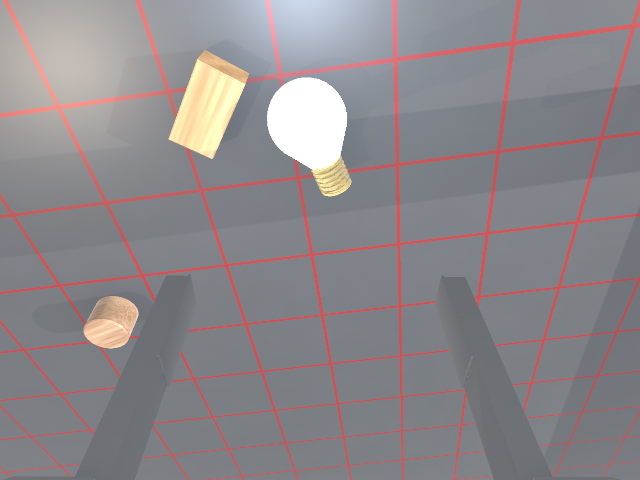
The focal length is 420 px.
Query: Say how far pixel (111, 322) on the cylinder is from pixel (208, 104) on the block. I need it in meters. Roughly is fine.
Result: 0.16
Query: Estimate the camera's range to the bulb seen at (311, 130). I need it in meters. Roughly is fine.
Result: 0.18
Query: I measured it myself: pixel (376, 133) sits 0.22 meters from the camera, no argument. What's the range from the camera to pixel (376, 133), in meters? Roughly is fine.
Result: 0.22
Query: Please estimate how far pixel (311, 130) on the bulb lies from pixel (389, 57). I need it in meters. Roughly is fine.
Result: 0.06
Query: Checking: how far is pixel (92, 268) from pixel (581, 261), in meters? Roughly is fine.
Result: 0.32
